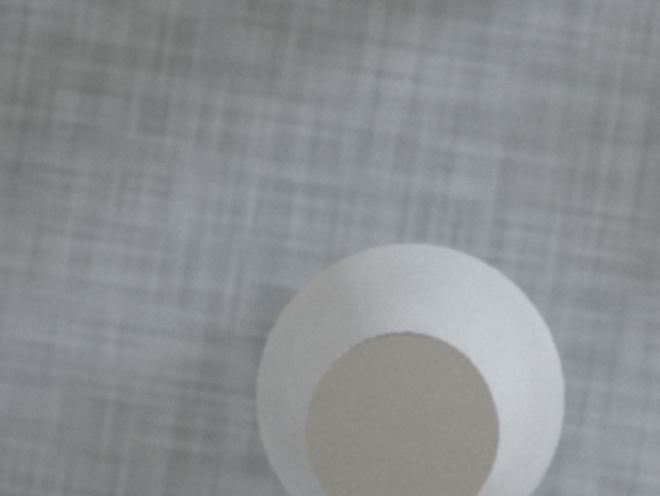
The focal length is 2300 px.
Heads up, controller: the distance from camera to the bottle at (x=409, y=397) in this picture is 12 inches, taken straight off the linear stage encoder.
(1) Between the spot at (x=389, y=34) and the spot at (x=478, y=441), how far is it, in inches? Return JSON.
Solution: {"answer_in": 8.4}
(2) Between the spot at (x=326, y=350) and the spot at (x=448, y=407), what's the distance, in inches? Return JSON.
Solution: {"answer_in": 2.2}
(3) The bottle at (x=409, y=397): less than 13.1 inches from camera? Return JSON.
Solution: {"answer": true}
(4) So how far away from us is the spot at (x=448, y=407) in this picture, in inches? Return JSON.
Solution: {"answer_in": 12}
